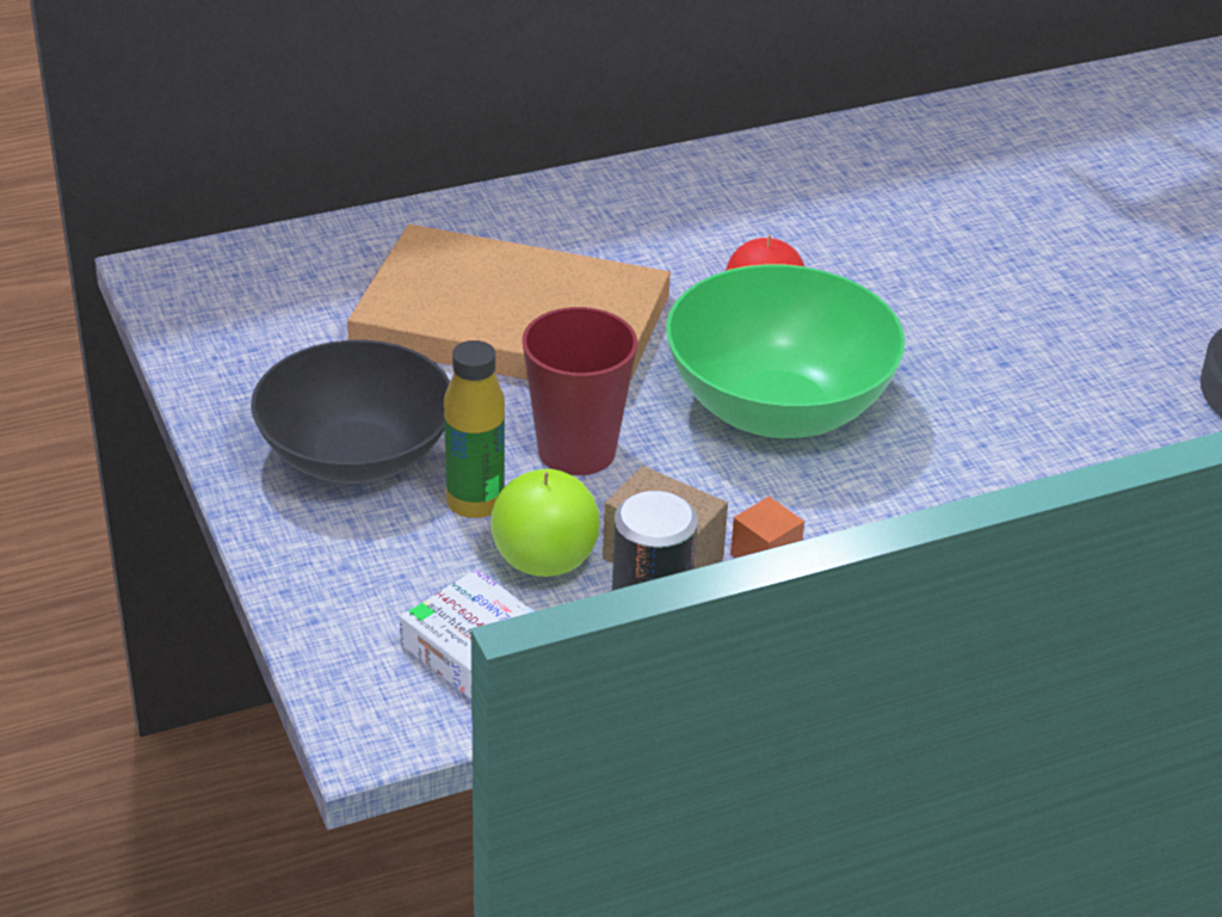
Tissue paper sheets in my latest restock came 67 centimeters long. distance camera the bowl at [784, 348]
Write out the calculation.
True span ~ 17.6 cm
Opposite edges: (670, 346), (901, 357)
Span in the image = sqrt((901 - 670)**2 + (357 - 346)**2) = 231 px
Focal length ~ 2290 px
Distance from the camera = focal length * true span / span in the image = 2290 * 17.6 / 231 = 174.5 cm
